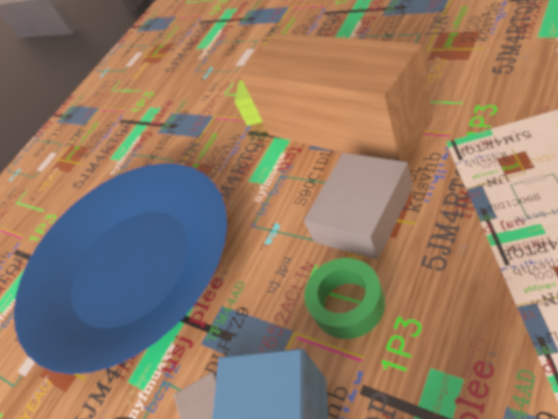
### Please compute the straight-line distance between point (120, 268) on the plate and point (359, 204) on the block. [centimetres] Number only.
21.8

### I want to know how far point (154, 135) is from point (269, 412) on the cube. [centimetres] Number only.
36.8

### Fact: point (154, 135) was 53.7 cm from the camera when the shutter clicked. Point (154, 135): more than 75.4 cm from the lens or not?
No

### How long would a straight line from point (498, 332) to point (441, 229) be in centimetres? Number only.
8

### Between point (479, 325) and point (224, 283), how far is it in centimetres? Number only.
18.2

